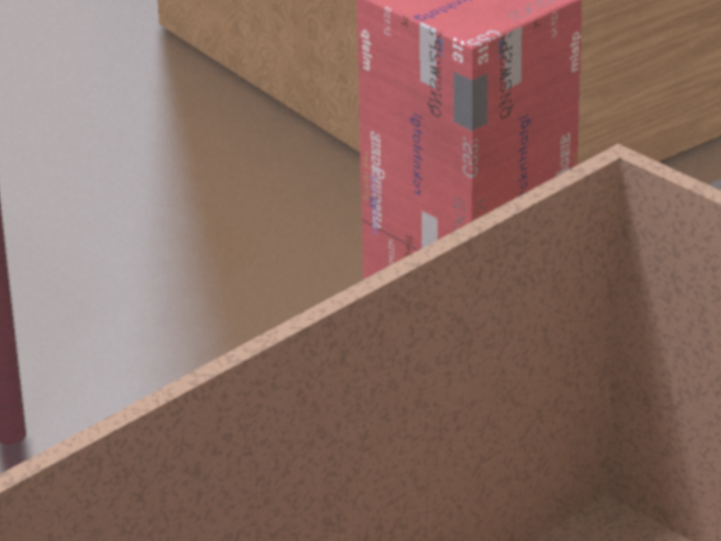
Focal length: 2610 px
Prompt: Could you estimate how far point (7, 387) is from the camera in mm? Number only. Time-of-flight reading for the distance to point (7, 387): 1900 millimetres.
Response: 1900

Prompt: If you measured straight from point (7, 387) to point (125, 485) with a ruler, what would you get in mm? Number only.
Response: 1155

